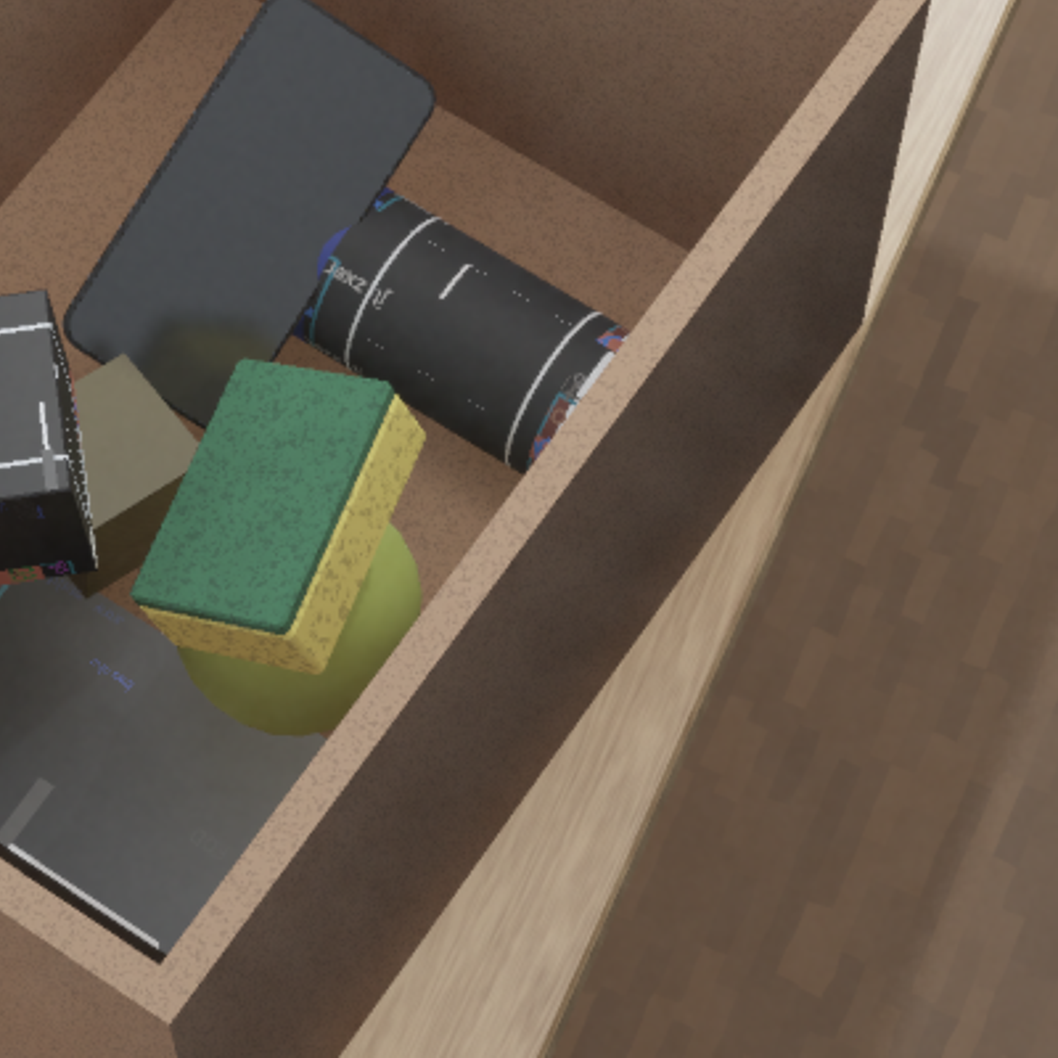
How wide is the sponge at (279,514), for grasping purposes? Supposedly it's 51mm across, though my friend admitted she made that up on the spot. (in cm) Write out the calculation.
Depth: about 112.6 cm
Edges: (186, 471), (375, 554)
Size in pixels = sqrt((375 - 186)^2 + (554 - 471)^2) = 206 px
Focal length: about 3620 px
Real size = depth * size in pixels / focal length = 112.6 * 206 / 3620 = 6.4 cm
